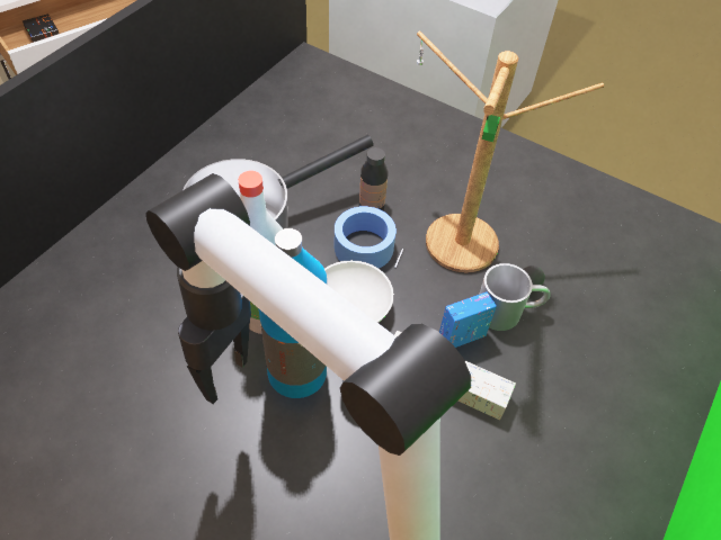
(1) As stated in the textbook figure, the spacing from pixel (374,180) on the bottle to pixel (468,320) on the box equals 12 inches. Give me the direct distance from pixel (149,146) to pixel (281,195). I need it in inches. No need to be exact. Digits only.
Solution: 11
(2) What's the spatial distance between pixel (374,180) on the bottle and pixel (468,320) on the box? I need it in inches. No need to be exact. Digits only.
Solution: 12
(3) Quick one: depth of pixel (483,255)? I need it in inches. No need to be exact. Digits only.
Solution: 46
